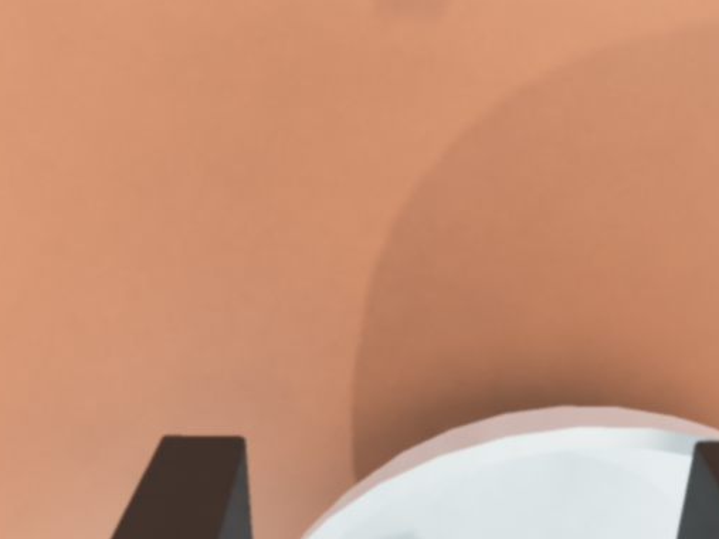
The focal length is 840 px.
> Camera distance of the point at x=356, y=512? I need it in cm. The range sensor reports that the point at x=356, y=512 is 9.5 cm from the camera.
The stated value is 9.5 cm.
